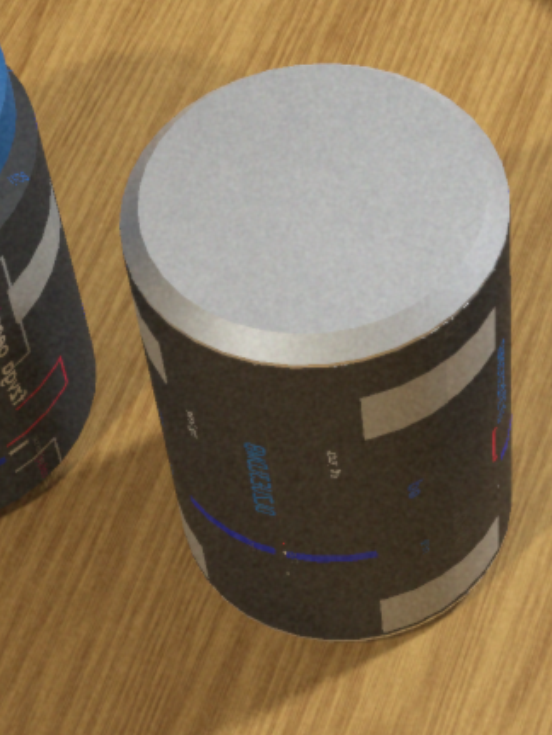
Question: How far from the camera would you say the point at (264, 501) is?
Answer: around 0.455 meters

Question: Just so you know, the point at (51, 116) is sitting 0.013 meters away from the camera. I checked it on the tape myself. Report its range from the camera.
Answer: 0.013 meters can't be right. It looks like about 0.598 meters.

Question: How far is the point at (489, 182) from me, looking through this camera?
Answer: around 0.43 meters

